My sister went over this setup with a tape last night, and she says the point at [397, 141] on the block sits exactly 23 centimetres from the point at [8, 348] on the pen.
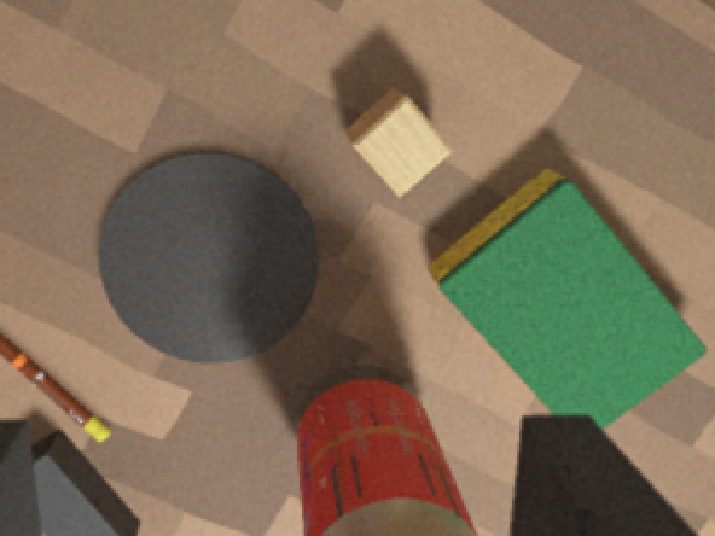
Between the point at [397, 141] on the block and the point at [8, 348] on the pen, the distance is 23 centimetres.
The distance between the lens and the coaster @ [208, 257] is 38.9 centimetres.
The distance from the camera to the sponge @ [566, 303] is 39.1 centimetres.
